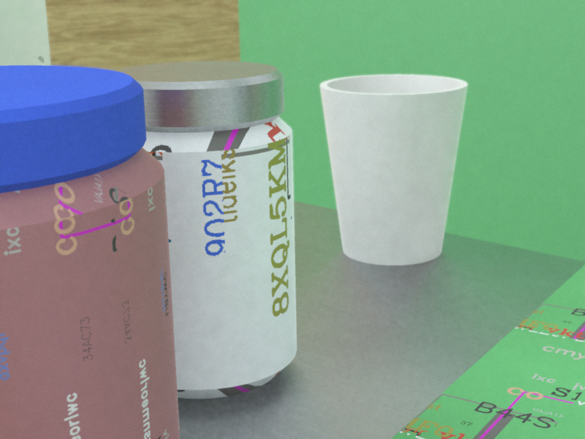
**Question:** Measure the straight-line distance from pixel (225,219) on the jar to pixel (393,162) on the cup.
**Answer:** 14.4 centimeters.

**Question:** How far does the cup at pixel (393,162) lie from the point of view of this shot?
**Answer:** 41.7 centimeters.

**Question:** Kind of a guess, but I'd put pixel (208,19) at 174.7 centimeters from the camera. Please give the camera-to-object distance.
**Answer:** 328.5 centimeters.

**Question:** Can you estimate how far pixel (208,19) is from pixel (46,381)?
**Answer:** 319.4 centimeters.

